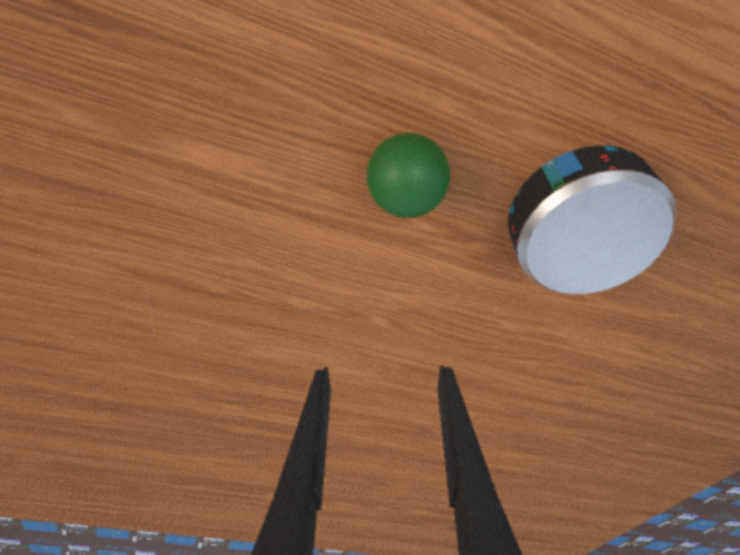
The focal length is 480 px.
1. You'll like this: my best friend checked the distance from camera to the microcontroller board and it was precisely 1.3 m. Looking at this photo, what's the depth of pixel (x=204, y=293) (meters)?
0.332
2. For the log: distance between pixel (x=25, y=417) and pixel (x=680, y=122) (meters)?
0.541
